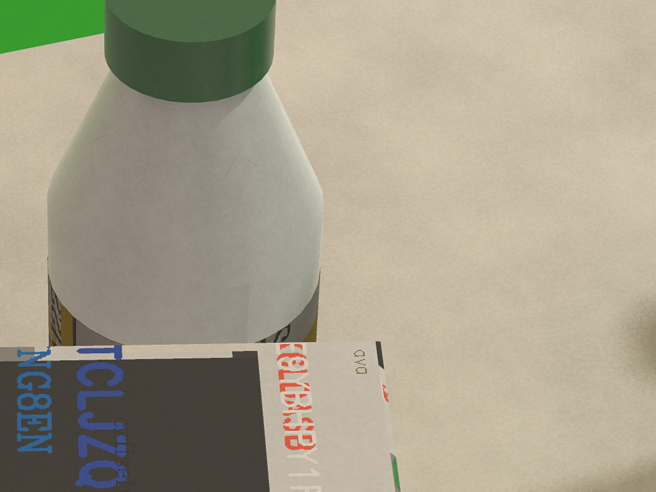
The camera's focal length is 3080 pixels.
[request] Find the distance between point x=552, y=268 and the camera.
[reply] 0.723 m
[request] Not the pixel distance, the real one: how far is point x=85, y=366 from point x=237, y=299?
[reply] 0.157 m
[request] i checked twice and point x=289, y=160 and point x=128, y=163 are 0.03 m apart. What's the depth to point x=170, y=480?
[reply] 0.377 m
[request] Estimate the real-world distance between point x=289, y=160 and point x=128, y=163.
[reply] 0.03 m
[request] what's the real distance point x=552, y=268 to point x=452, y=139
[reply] 0.052 m
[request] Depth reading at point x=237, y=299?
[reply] 0.546 m
